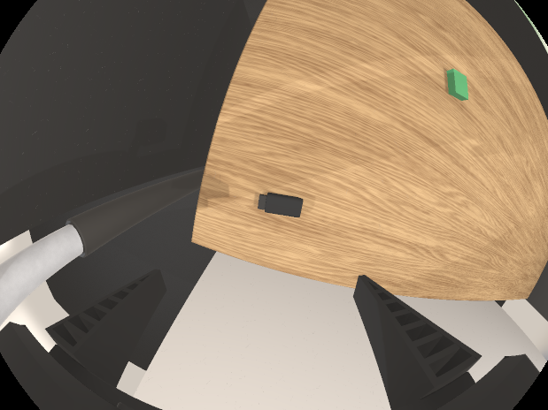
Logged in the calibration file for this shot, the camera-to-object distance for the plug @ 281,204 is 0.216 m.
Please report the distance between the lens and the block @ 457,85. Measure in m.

approximately 0.147 m

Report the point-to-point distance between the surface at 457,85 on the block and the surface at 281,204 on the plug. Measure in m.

approximately 0.305 m

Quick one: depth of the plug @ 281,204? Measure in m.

0.216 m

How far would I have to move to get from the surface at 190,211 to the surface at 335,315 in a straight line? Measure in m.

approximately 1.018 m

